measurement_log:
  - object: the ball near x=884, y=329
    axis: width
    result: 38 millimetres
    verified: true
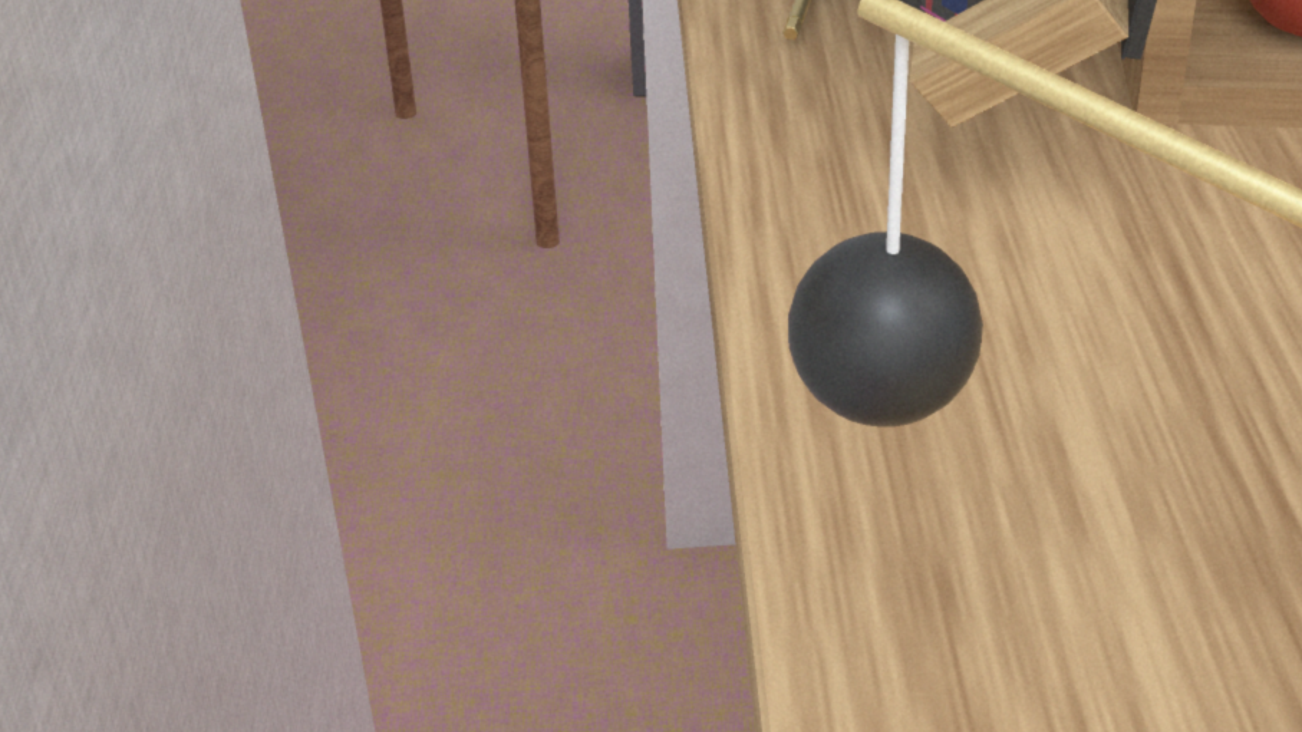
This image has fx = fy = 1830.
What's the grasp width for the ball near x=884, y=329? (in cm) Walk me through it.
Physical size ≈ 3.8 cm (as stated)
So the width is 3.8 cm.
